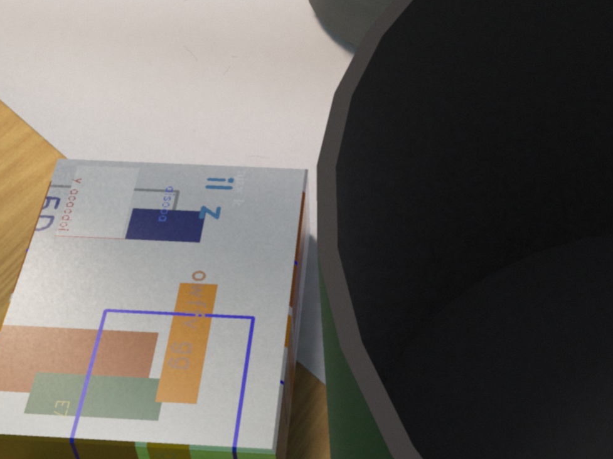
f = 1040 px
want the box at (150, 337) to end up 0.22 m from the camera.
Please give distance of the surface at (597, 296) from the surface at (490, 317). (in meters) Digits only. 0.031
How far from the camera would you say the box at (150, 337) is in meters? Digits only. 0.25
